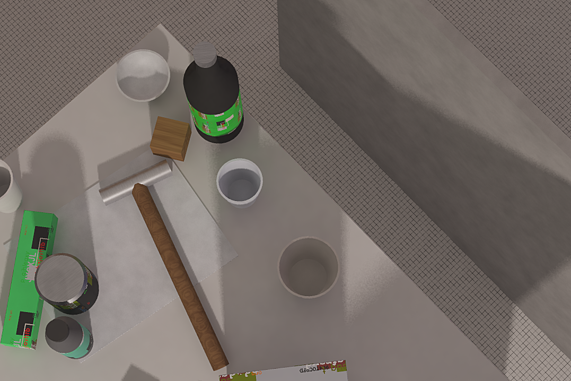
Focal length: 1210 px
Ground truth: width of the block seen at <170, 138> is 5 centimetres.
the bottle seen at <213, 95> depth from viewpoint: 152 centimetres
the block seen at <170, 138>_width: 5 centimetres
